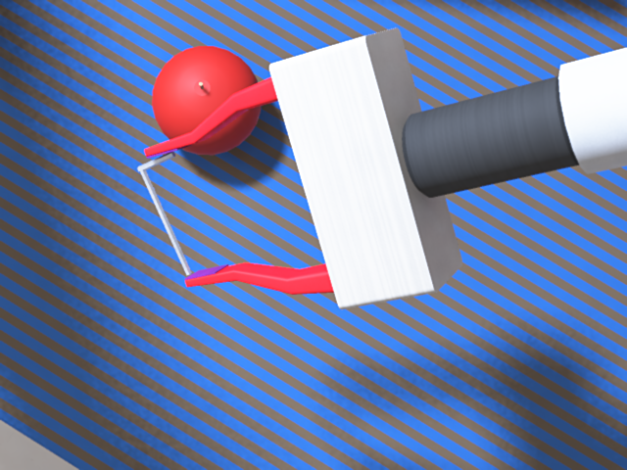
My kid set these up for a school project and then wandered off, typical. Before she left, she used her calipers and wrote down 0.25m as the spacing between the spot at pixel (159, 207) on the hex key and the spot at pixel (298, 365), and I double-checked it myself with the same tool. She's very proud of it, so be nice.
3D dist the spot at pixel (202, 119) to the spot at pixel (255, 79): 0.052m
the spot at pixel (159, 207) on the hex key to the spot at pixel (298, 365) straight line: 0.25m
